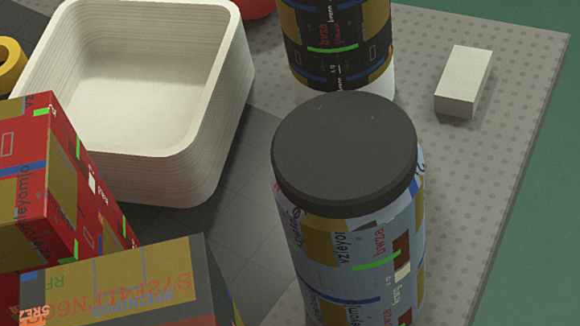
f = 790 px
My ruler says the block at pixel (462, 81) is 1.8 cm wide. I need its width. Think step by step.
Actual span = 1.8 cm (as stated)
No estimate is needed, so the answer is 1.8 cm.
